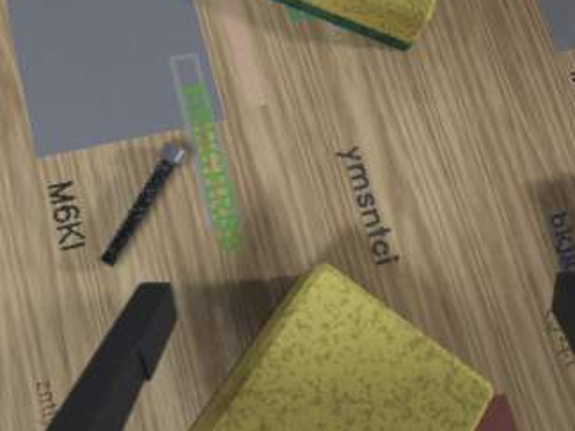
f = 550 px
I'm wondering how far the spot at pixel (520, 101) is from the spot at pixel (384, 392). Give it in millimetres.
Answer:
Approximately 133mm.
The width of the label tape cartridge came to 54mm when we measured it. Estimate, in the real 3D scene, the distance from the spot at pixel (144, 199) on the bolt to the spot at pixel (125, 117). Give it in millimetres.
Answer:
32mm
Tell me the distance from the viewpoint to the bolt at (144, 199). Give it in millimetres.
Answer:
Approximately 183mm.
